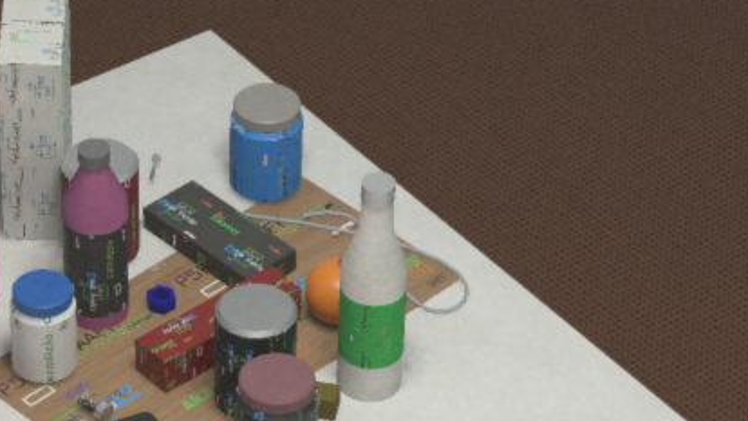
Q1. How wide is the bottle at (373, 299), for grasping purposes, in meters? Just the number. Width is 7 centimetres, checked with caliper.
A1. 0.07

